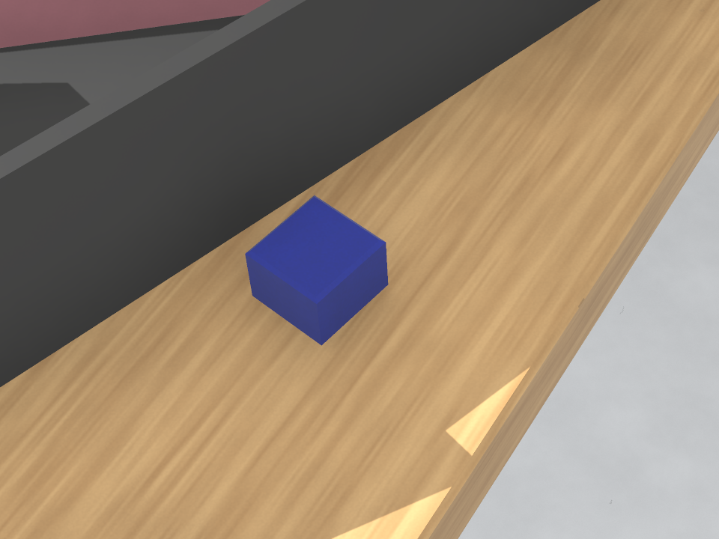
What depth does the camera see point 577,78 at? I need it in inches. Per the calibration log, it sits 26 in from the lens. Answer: 26 in
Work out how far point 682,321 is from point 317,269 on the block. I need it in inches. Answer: 42.4 in
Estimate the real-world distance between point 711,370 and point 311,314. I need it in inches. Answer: 41.3 in
